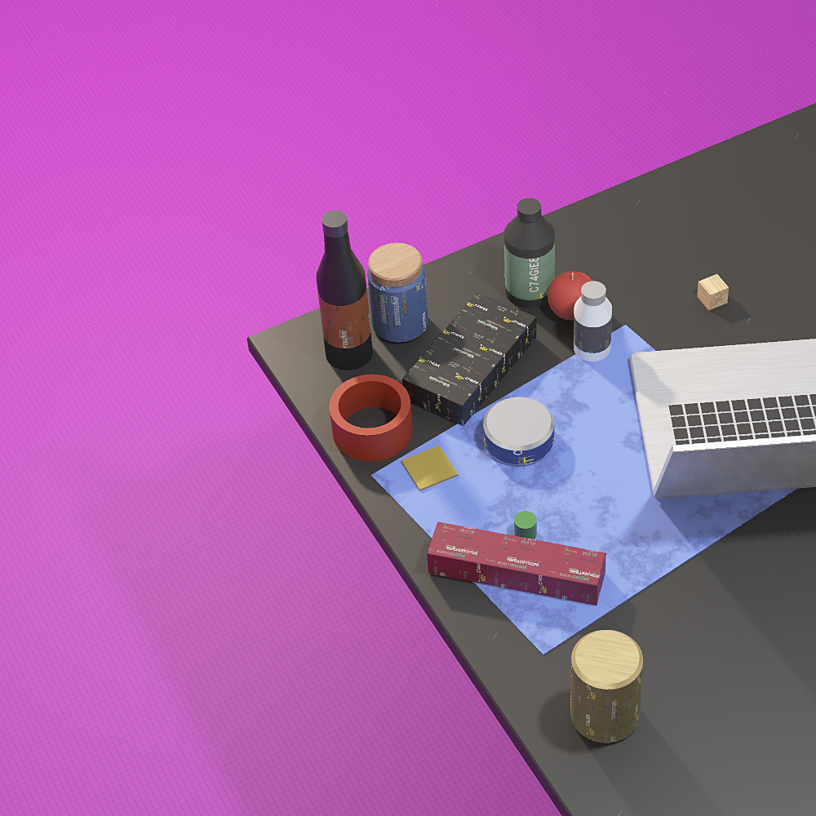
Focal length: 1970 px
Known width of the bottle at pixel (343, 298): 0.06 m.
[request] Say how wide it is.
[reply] 0.06 m
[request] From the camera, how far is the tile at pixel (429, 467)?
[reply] approx. 2.38 m
